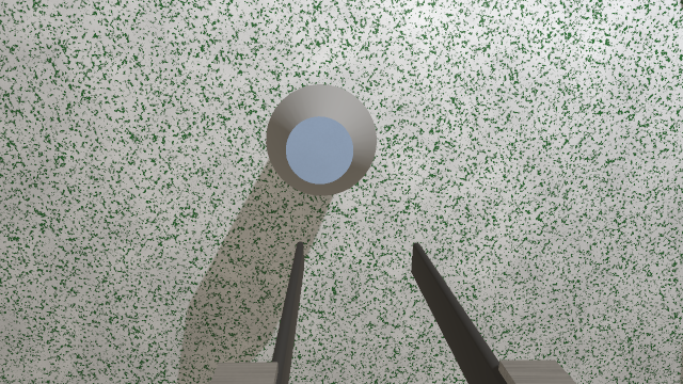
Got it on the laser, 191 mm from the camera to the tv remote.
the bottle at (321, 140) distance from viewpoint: 159 mm.
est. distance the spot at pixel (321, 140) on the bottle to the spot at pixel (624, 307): 431 mm.
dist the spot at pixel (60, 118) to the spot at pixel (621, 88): 536 mm.
